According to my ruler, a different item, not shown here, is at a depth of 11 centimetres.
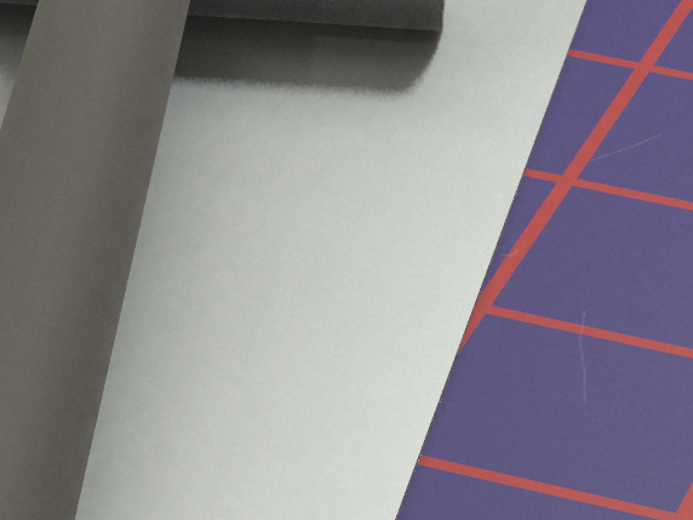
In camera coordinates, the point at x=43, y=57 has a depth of 62.2 centimetres.
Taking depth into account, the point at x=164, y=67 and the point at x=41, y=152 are 4.9 centimetres apart.
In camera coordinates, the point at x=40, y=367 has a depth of 53.9 centimetres.
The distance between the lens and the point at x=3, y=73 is 66.9 centimetres.
